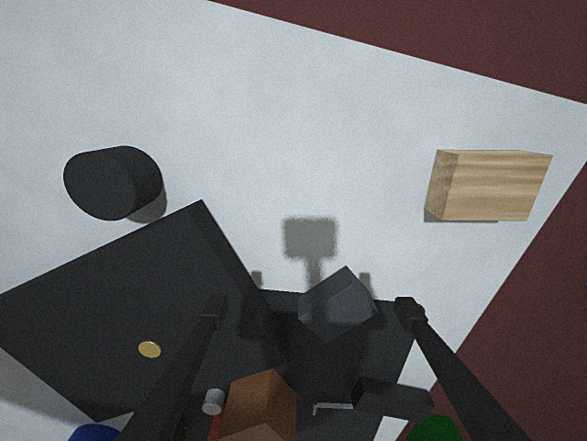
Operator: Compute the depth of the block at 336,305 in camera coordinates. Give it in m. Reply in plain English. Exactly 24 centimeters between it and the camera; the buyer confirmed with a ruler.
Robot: The answer is 0.24 m.
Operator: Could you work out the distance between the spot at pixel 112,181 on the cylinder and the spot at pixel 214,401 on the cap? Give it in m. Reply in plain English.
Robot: It comes to 0.307 m.
